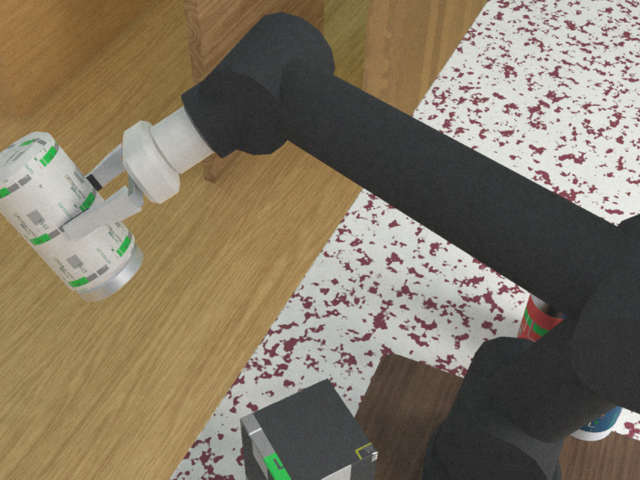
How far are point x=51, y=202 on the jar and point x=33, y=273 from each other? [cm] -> It comes to 113.8 cm.
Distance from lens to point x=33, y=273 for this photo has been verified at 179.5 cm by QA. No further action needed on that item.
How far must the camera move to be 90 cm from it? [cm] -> That would be 89.5 cm.
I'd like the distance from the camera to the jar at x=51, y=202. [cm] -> It's 72.6 cm away.
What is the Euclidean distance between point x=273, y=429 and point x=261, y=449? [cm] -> 1.7 cm
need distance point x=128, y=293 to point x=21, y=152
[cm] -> 106.8 cm
